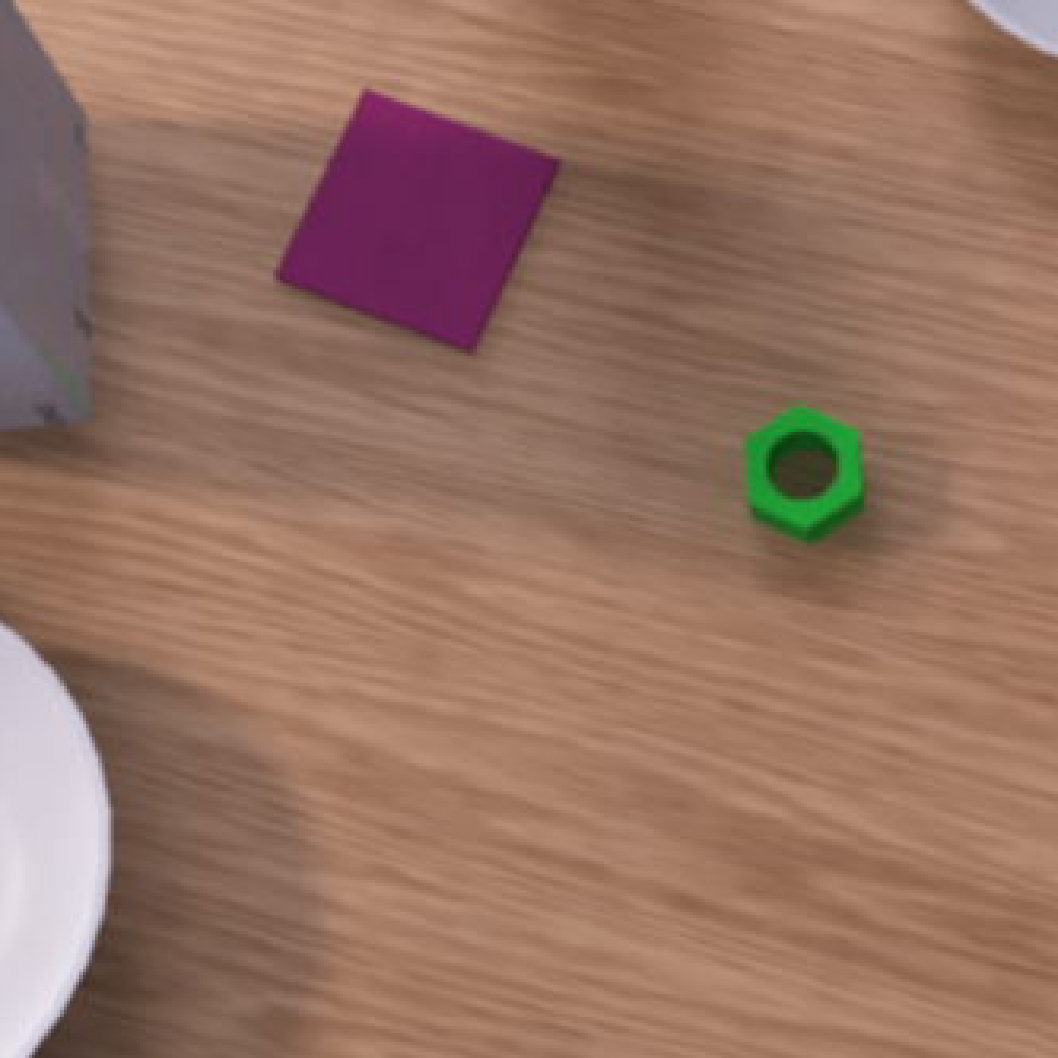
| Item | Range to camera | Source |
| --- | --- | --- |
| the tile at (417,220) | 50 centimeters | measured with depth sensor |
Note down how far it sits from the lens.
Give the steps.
Distance from the camera ≈ 50.0 cm (as stated)
There's nothing to calculate: the depth is 50.0 cm.
